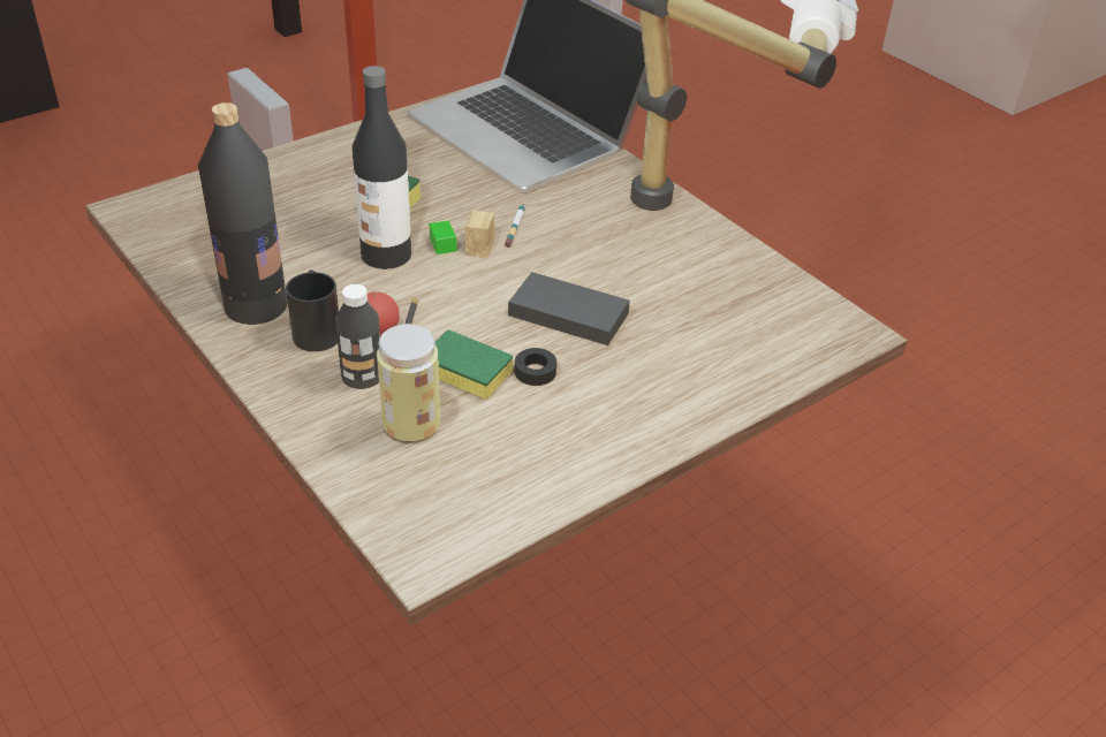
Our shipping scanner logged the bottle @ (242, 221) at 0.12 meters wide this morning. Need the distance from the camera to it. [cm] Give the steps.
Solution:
True size ≈ 12.0 cm, as given
Edges: (207, 219), (273, 207)
Apparent size = √((273 - 207)² + (219 - 207)²) = 67 px
Focal length ≈ 1190 px
Distance from the camera = focal length × true size / apparent size = 1190 × 12.0 / 67 = 213.1 cm
